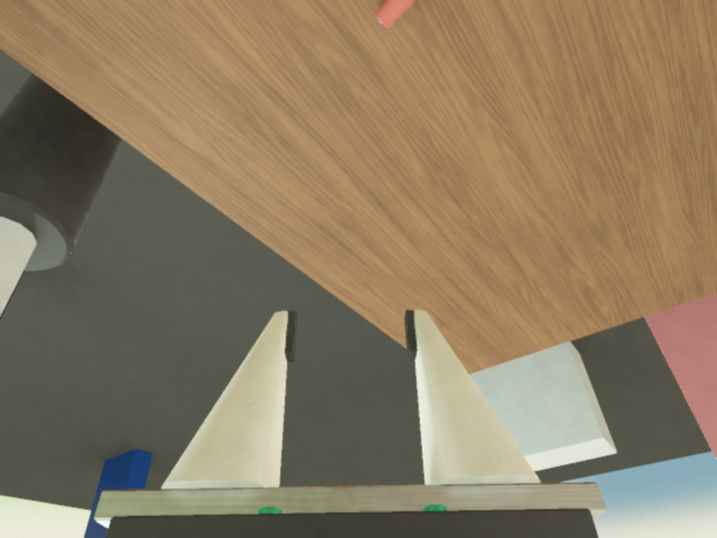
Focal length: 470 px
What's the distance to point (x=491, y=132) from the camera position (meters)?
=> 0.329
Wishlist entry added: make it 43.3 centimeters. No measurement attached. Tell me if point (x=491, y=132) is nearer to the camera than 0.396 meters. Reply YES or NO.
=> YES
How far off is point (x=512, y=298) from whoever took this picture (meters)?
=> 0.489
